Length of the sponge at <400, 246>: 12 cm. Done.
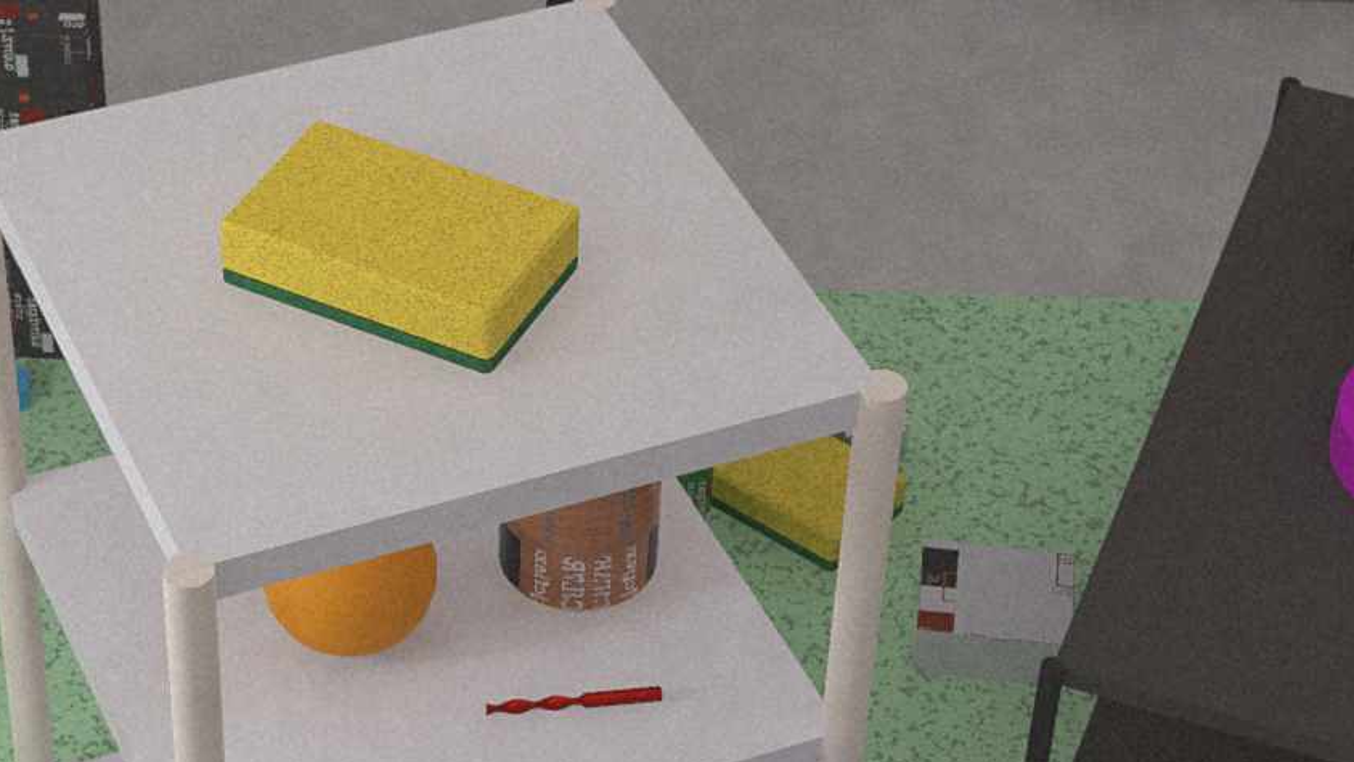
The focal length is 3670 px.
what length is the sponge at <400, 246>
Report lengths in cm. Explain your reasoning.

Physical size ≈ 12.0 cm (given)
No estimate is needed, so the answer is 12.0 cm.
